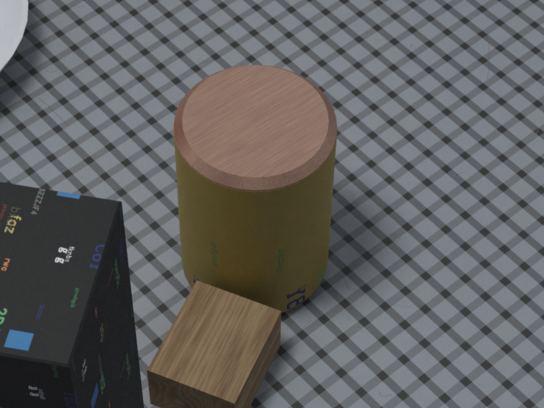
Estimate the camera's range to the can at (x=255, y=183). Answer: 67.2 cm
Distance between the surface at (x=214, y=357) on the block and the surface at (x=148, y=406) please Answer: 4.5 cm
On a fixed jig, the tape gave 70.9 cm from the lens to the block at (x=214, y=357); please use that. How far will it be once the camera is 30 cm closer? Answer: 40.9 cm
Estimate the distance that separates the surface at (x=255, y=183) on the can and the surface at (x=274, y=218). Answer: 2.6 cm
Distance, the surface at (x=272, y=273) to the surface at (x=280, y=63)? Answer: 17.5 cm
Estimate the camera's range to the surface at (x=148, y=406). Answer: 72.8 cm
